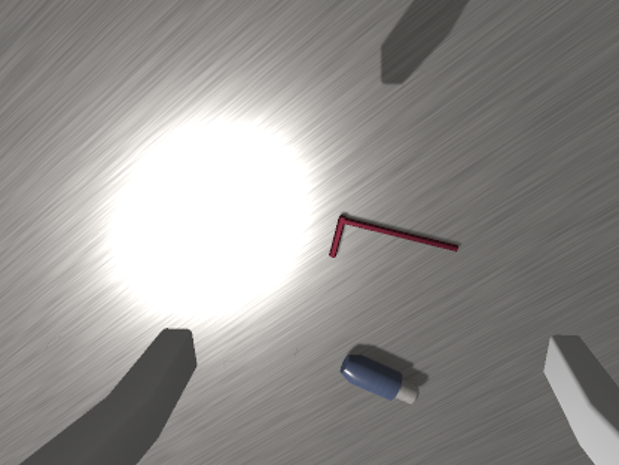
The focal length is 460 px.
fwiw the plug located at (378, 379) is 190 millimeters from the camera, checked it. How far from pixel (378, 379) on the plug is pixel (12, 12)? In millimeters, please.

Straight line: 182 millimeters.

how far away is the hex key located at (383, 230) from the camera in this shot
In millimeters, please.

The camera is 169 millimeters from the hex key located at (383, 230).

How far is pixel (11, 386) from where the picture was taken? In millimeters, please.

That's 233 millimeters.

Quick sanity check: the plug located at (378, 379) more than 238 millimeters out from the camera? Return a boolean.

False

